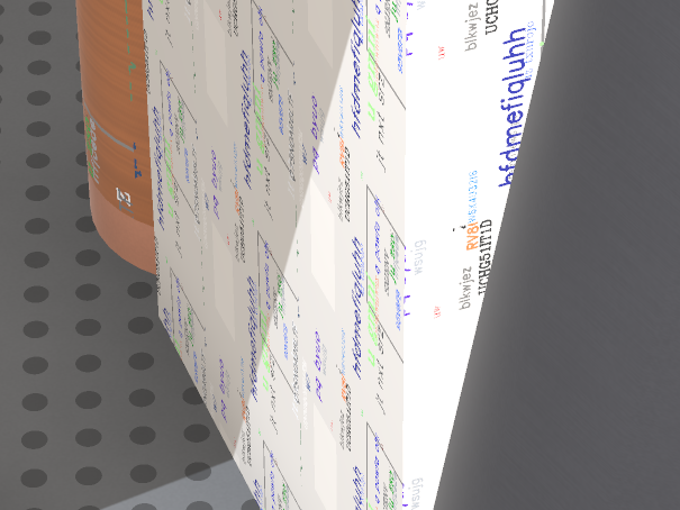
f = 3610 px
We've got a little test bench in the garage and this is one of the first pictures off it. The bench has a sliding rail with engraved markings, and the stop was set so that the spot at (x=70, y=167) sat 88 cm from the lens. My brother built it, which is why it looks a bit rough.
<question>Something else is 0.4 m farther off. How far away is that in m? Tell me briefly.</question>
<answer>That comes to 1.28 m.</answer>
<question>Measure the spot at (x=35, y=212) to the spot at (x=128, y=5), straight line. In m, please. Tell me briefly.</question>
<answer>0.086 m</answer>
